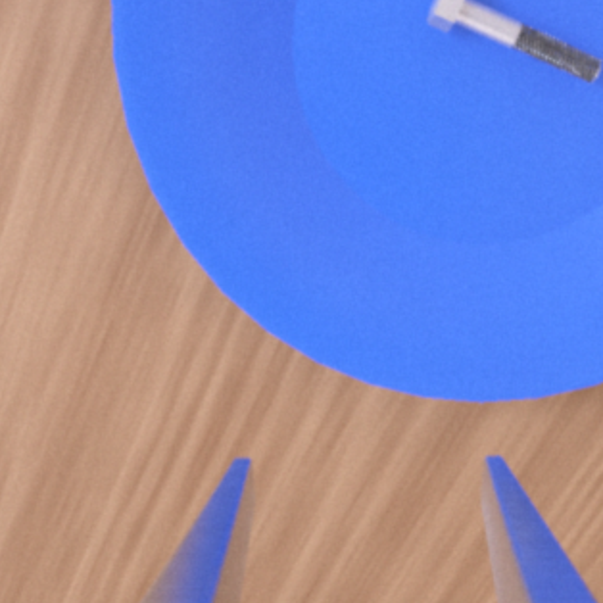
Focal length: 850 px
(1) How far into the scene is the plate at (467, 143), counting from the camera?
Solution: About 20 centimeters.
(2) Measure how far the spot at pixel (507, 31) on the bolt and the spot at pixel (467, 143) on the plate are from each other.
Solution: About 2.8 centimeters.
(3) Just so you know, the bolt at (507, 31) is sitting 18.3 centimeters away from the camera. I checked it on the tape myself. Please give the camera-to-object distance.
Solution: 18.3 centimeters.
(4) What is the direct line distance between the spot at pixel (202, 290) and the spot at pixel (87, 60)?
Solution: About 6.1 centimeters.
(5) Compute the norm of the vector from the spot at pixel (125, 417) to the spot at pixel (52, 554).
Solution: About 5.5 centimeters.
